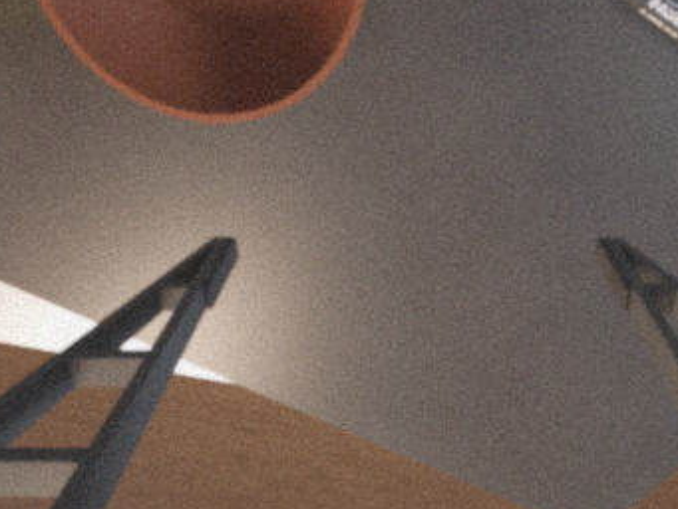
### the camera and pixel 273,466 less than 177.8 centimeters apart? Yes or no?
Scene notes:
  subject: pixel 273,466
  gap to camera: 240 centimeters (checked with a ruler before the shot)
No.

